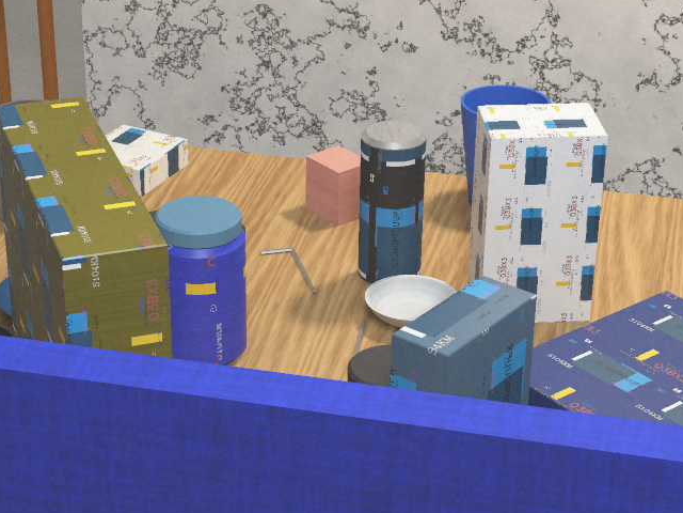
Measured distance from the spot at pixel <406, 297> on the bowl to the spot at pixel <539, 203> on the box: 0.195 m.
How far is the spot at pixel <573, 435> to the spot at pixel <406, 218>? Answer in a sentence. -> I get 1.192 m.
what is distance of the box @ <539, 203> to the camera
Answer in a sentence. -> It's 1.811 m away.
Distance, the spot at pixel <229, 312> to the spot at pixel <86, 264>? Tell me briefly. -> Straight line: 0.595 m.
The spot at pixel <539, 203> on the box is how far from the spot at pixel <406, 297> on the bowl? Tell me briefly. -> 0.195 m, as you mentioned.
